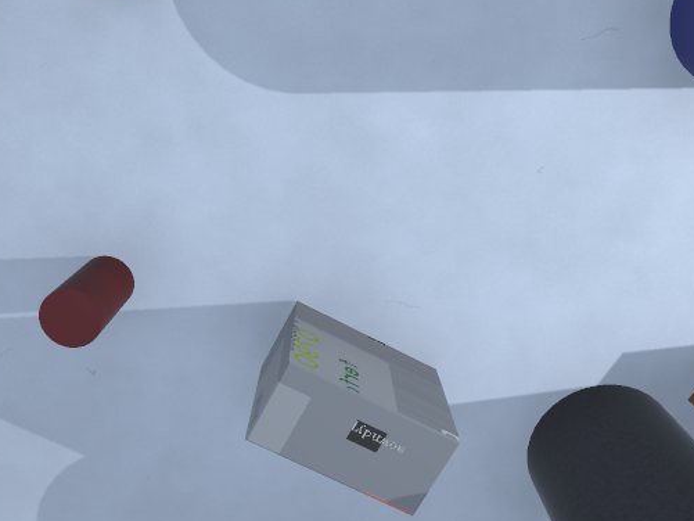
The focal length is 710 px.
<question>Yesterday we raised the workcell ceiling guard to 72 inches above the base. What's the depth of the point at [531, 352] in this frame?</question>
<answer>12.5 inches</answer>
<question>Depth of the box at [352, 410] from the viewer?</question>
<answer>9.9 inches</answer>
